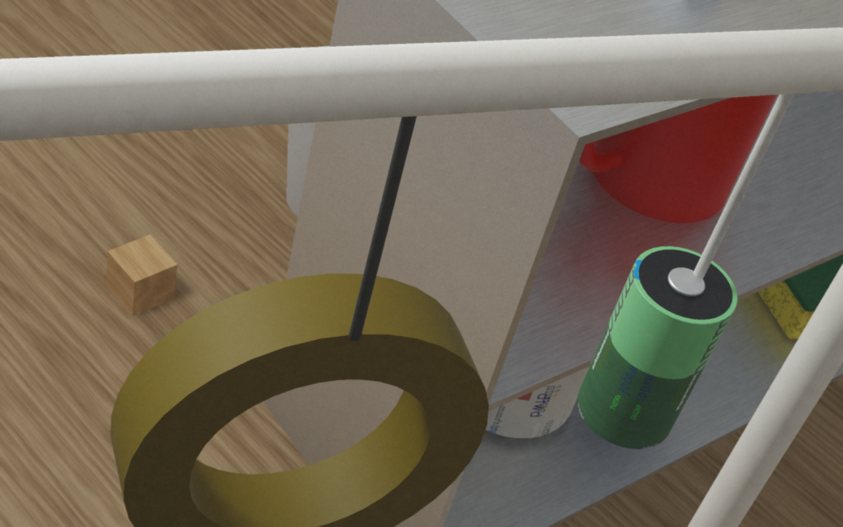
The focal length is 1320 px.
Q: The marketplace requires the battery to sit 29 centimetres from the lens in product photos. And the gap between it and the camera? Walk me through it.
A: Real span ≈ 3.2 cm
Endpoints: (608, 324), (701, 371)
Span in pixels = √((701 - 608)² + (371 - 324)²) = 104 px
Distance = focal length · real span / span in pixels = 1320 · 3.2 / 104 = 40.6 cm
